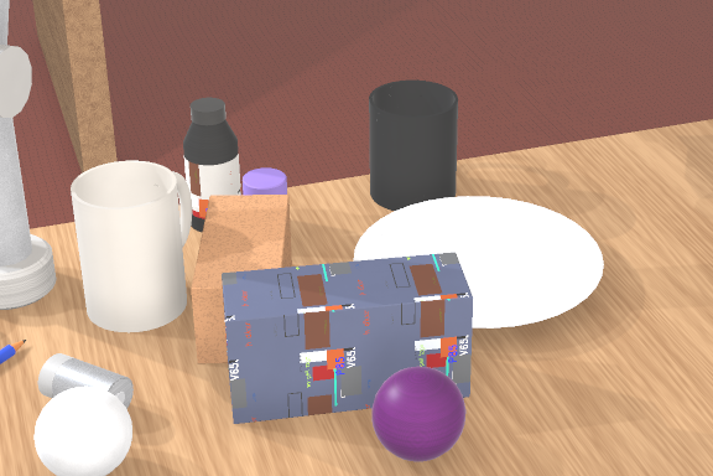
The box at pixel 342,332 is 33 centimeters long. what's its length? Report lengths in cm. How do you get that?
Actual size ≈ 33.0 cm, as given
There's nothing to calculate: the length is 33.0 cm.
